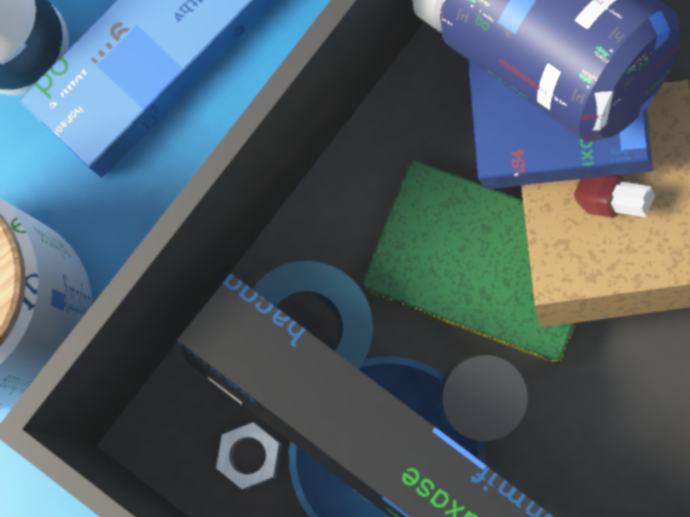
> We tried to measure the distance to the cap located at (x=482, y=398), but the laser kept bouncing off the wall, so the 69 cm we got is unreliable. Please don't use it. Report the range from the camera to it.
121 cm
